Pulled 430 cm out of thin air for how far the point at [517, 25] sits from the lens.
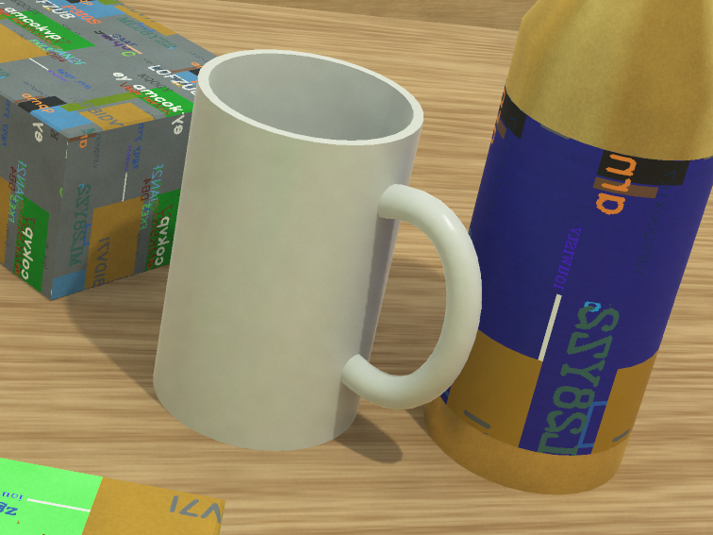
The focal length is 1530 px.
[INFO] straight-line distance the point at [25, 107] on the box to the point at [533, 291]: 17.6 cm
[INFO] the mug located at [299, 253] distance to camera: 42.6 cm
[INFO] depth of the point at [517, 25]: 343.8 cm
